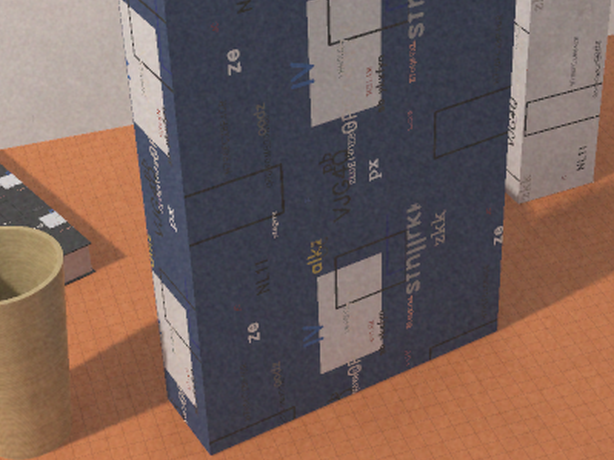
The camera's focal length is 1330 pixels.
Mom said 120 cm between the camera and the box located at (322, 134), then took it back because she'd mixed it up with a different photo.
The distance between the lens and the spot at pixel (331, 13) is 61 cm.
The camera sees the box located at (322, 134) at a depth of 64 cm.
